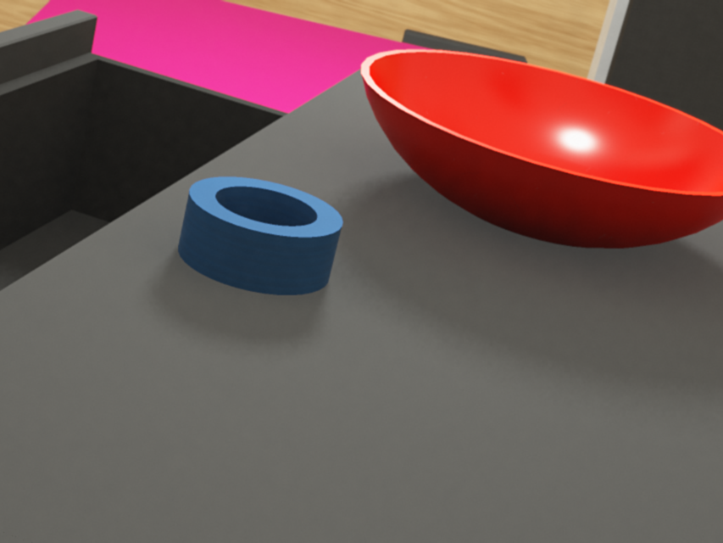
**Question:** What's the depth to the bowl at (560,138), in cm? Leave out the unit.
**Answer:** 63.8

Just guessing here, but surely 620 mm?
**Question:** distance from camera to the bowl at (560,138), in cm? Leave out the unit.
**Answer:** 63.8

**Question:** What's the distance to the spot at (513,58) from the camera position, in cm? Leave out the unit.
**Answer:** 272.2

